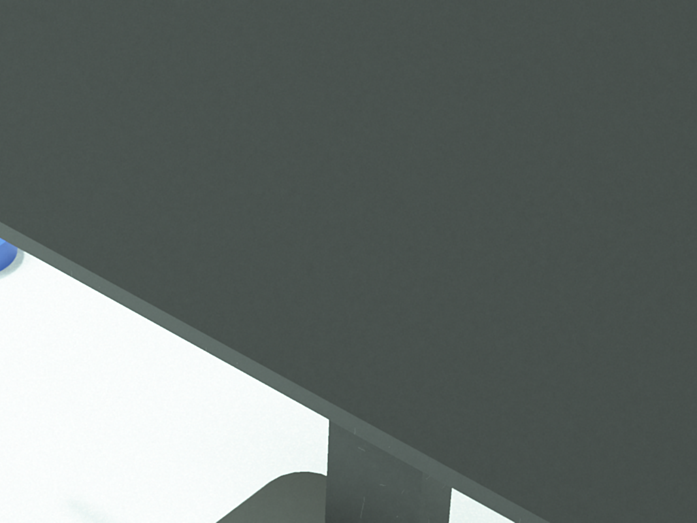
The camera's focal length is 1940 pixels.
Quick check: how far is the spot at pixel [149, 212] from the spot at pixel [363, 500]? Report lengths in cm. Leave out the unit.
16.8

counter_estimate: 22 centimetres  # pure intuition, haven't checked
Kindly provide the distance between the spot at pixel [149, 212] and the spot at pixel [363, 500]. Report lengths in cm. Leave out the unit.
16.8

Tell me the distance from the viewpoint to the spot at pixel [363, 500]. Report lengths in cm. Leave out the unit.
90.7

